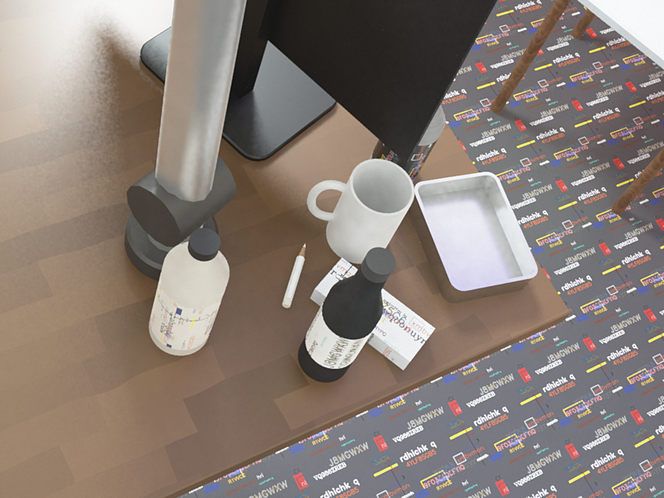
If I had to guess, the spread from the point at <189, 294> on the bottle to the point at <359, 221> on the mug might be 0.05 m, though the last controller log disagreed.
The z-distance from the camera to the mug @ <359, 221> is 1.24 m.
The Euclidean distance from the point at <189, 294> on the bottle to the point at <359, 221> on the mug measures 0.25 m.
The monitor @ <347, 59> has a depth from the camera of 1.24 m.
